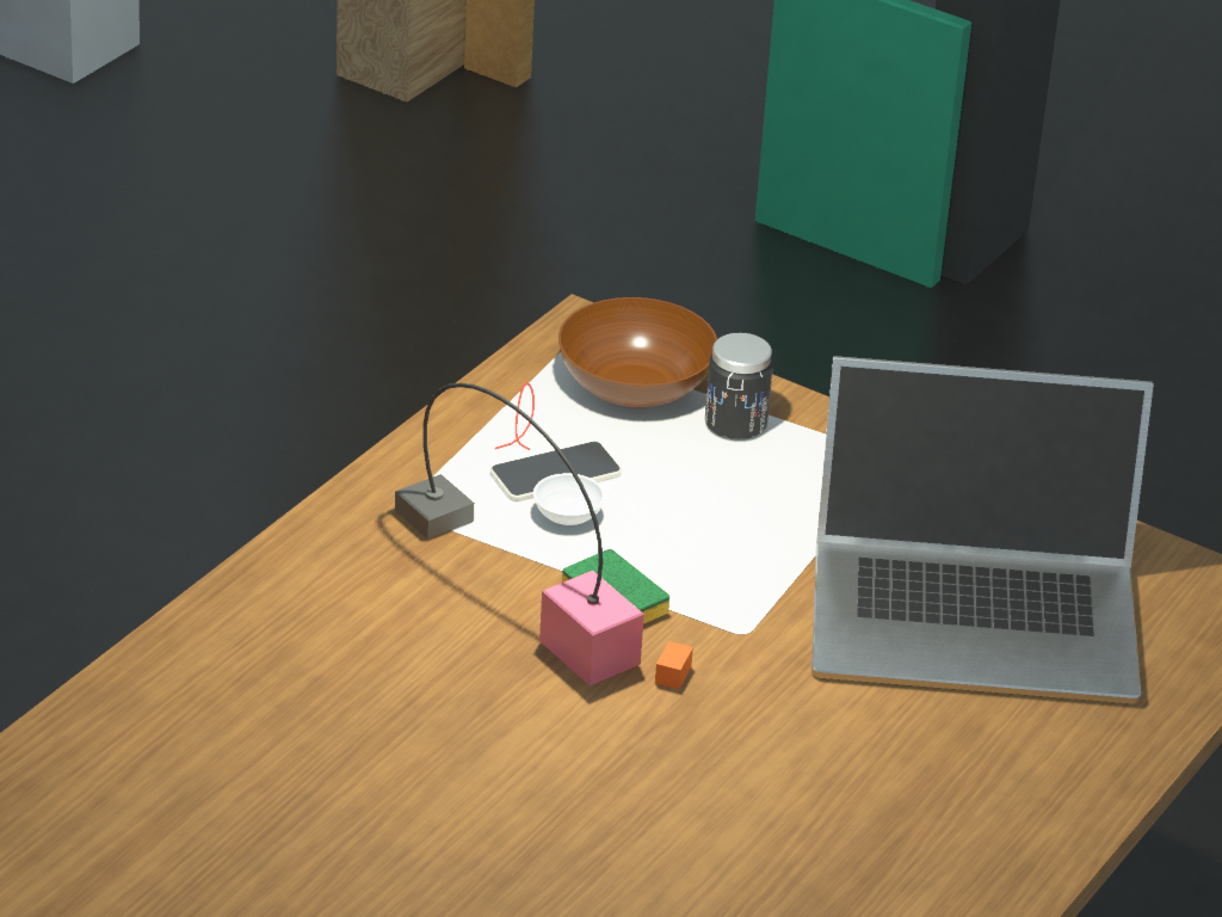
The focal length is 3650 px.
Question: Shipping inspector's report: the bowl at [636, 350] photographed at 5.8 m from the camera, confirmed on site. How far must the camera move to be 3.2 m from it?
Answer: 2.6 m.

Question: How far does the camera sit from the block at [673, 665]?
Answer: 5.12 m.

